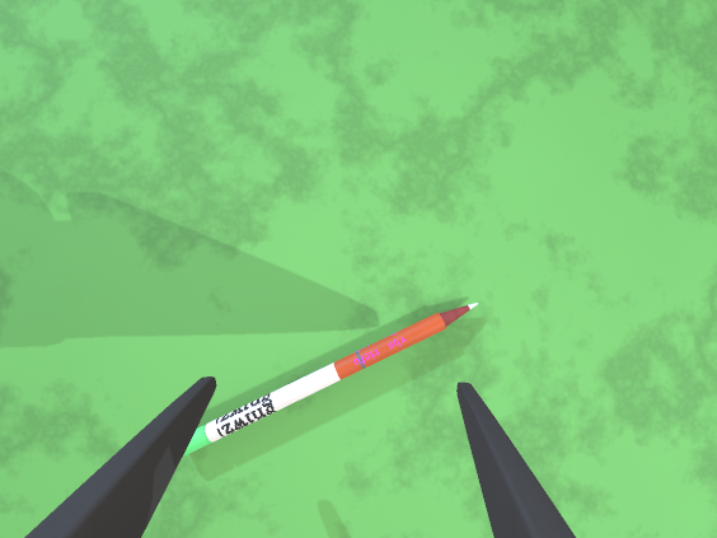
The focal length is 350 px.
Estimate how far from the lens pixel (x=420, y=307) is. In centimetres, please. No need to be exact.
about 14 centimetres
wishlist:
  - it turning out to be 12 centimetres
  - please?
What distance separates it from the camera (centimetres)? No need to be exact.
about 14 centimetres
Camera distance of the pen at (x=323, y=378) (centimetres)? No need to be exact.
about 13 centimetres
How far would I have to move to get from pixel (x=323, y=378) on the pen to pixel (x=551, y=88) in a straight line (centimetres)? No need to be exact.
about 15 centimetres
